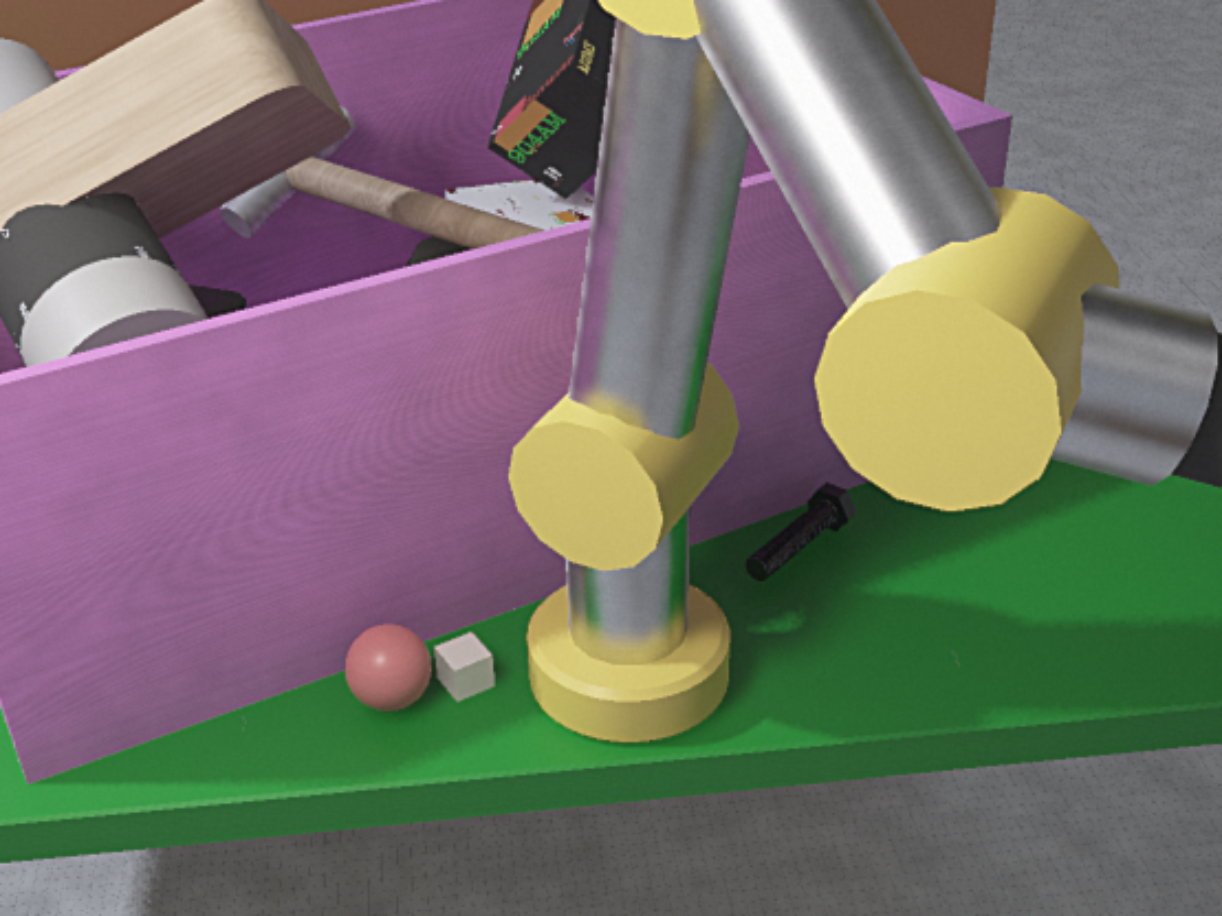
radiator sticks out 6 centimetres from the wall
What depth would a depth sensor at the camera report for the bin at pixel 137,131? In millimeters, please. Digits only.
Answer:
749
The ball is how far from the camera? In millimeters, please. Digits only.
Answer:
775
